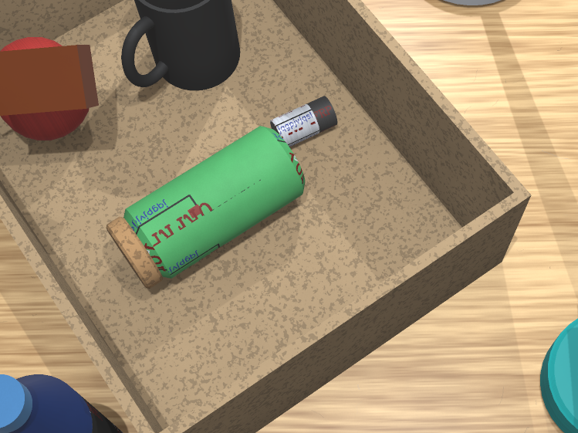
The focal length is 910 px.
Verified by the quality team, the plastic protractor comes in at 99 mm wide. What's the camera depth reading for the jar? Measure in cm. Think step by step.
True span ≈ 6.2 cm
Edge pixels: (186, 170), (231, 240)
Span in the image = sqrt((231 - 186)^2 + (240 - 170)^2) = 83 px
Depth = focal length * true span / span in the image = 910 * 6.2 / 83 = 68.0 cm
